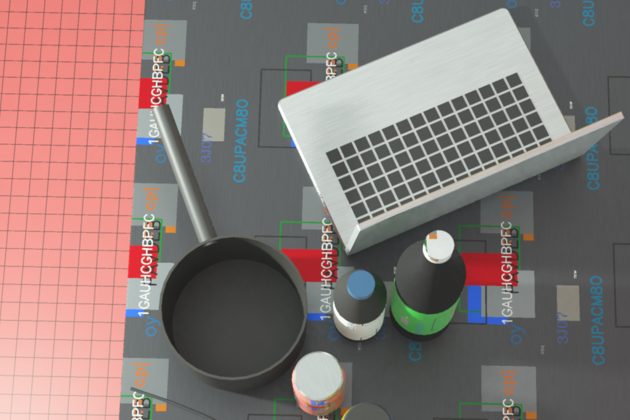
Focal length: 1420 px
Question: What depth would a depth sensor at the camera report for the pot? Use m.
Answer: Maybe 1.71 m.

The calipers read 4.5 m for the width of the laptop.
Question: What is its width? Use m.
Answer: It looks closer to 0.32 m, so I'd double-check that 4.5 m.

